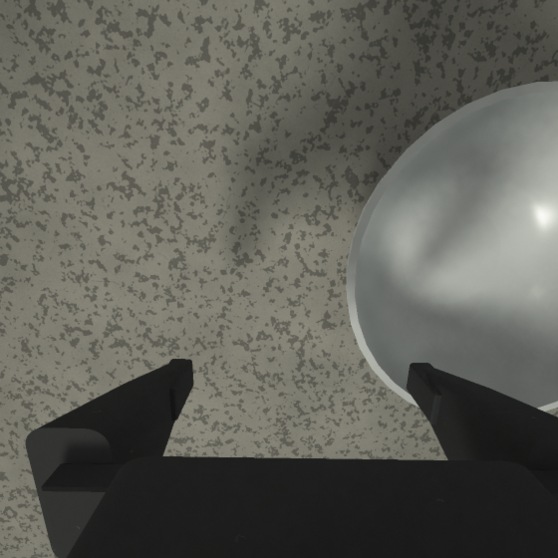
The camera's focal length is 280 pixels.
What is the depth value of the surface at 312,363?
about 6.4 in
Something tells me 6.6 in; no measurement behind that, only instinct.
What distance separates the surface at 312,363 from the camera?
about 6.4 in
